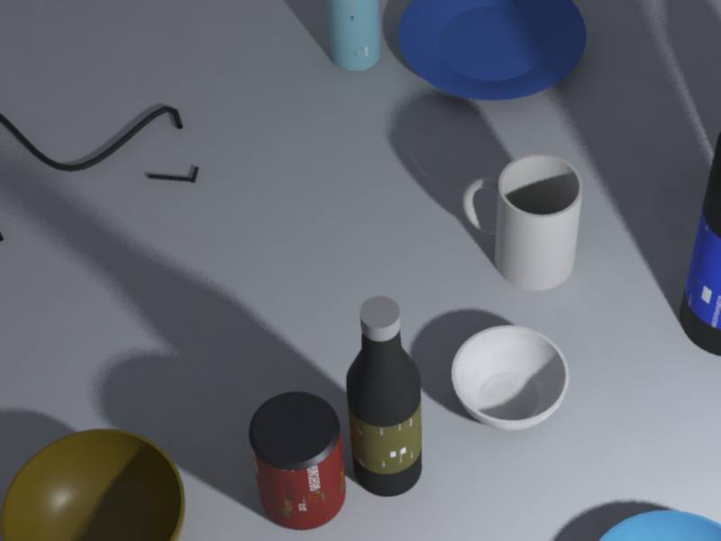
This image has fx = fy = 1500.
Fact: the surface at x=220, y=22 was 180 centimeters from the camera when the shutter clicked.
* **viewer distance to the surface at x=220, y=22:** 180 centimeters
